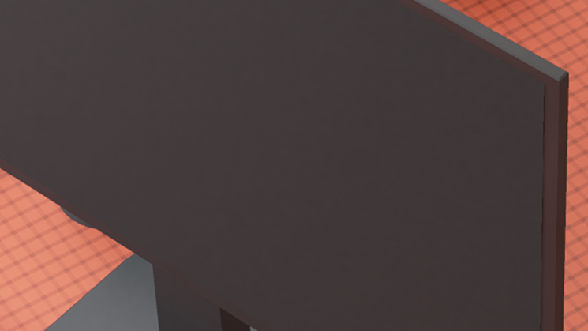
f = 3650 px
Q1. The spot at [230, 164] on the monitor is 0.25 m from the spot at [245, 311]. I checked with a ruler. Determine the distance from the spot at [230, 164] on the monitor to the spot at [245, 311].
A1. 0.25 m

